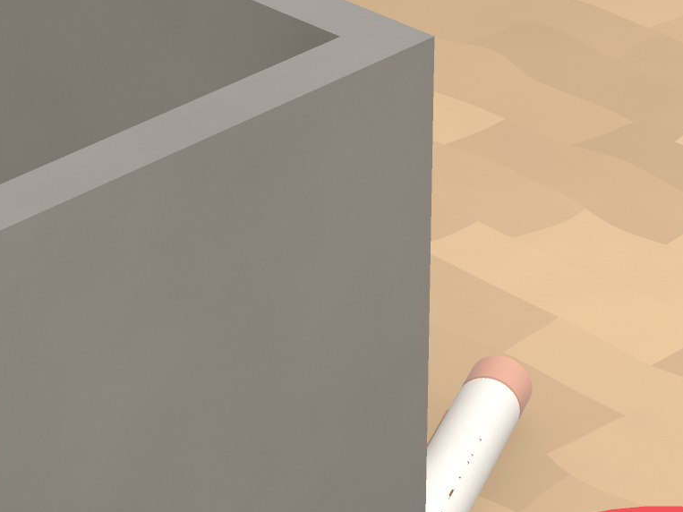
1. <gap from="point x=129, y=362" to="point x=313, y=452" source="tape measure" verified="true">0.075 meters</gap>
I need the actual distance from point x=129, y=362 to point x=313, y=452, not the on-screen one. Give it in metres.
0.075 meters.
